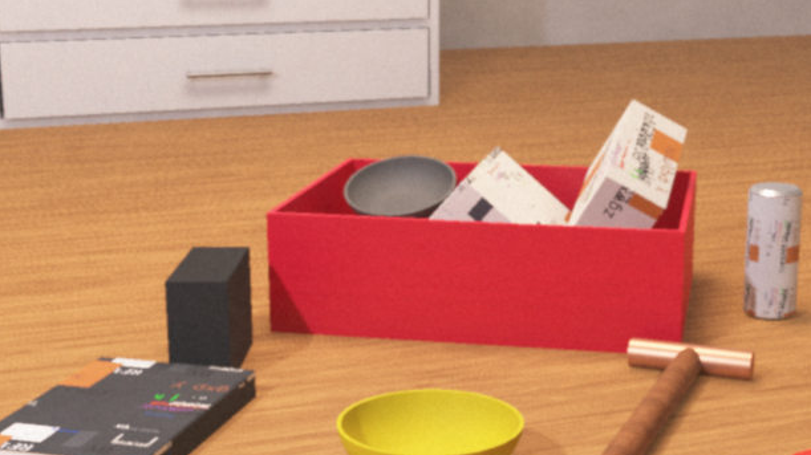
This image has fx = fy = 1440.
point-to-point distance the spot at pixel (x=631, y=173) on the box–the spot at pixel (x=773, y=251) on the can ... 6.5 inches
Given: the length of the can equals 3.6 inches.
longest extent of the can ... 3.6 inches
